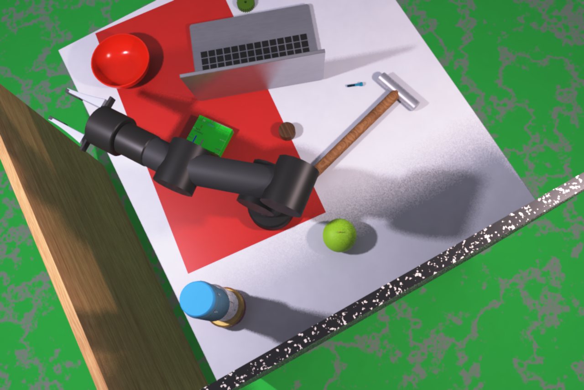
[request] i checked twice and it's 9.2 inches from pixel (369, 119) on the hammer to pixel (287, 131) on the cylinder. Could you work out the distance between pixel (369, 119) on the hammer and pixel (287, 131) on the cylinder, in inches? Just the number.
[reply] 9.2
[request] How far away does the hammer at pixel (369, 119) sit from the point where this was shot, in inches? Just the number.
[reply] 61.3
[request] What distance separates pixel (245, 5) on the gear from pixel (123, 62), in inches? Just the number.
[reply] 16.1
